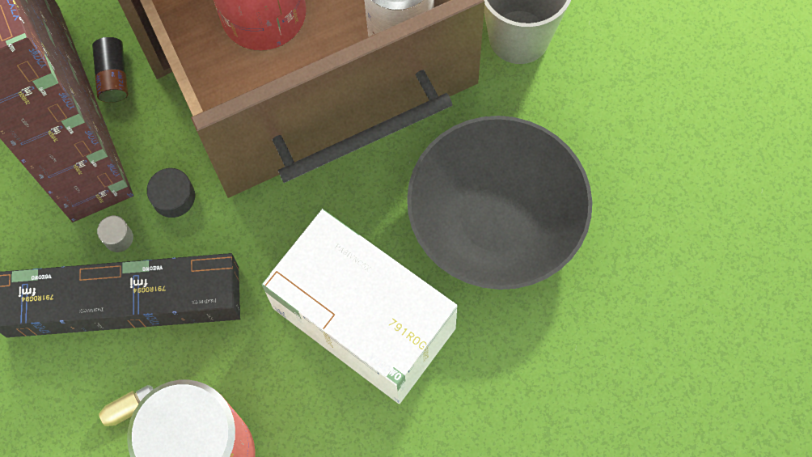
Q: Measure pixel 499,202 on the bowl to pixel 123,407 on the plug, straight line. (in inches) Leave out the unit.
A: 13.2
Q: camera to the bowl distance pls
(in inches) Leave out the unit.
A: 38.8
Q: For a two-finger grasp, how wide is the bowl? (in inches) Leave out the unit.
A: 5.5
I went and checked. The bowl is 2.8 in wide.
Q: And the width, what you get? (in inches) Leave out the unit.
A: 2.8
